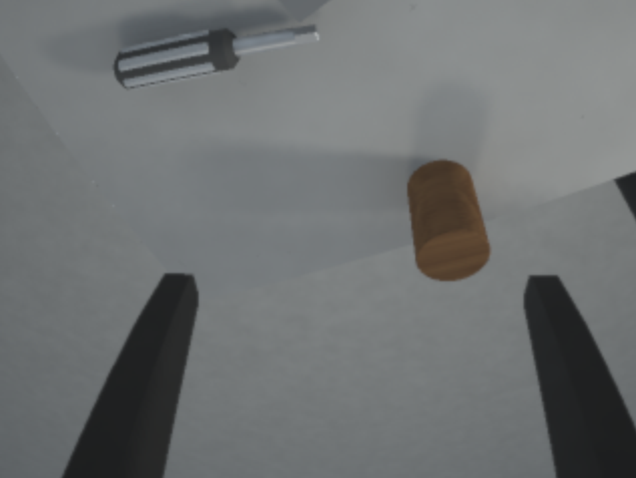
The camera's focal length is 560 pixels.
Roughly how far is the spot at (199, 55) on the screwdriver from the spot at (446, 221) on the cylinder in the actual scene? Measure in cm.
Approx. 13.6 cm.
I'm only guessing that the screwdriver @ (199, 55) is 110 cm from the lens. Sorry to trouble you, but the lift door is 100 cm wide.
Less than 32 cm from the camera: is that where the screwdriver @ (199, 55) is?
Yes.
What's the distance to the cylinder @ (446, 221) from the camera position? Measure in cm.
Approx. 25.7 cm.
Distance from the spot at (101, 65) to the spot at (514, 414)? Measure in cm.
Approx. 231.8 cm.
